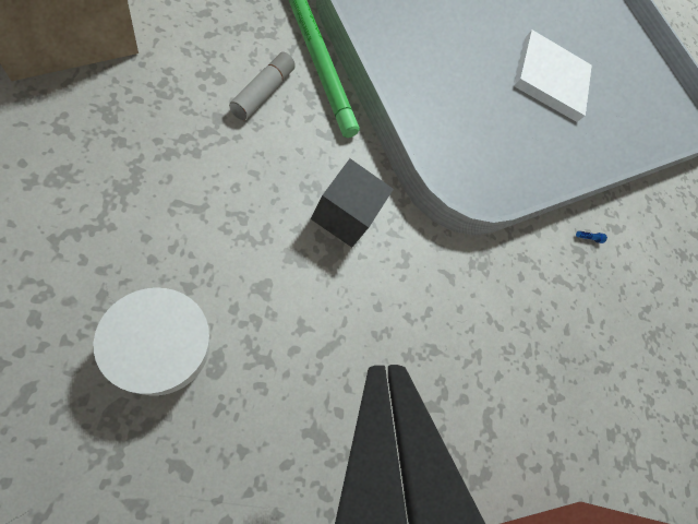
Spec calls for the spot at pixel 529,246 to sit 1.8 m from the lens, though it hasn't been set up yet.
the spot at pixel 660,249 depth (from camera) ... 0.265 m
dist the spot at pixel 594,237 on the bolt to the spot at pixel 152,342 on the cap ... 0.241 m
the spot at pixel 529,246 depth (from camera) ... 0.233 m
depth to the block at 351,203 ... 0.179 m
